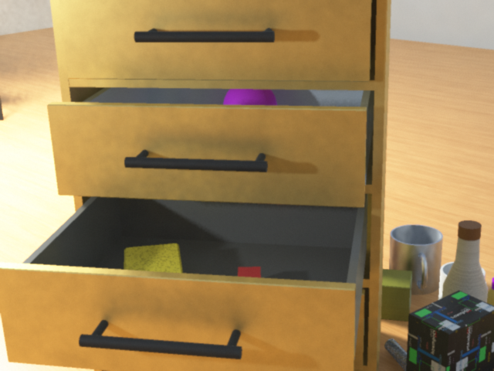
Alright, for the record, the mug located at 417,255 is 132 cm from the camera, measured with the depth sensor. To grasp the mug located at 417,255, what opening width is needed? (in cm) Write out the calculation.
Depth = 132.0 cm (from the question)
Endpoints: (389, 258), (440, 260)
Span in the image = √((440 − 389)² + (260 − 258)²) = 51 px
Focal length ≈ 770 px
True span = depth × span in the image ÷ focal length = 132.0 × 51 ÷ 770 = 8.7 cm
